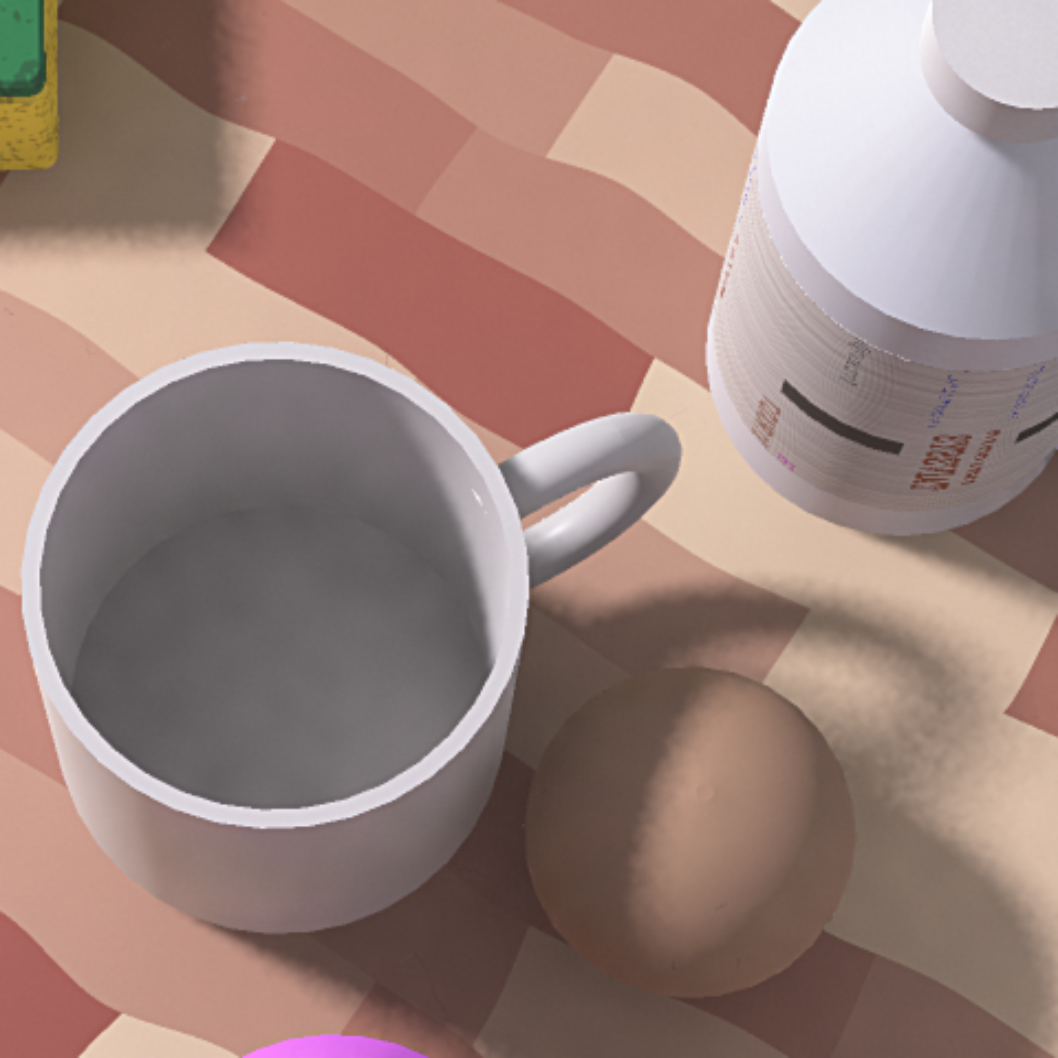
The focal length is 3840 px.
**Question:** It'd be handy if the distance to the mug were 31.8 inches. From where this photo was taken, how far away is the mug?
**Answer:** I'd estimate 27.5 inches.

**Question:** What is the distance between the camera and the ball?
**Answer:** Somewhere near 24.9 inches.

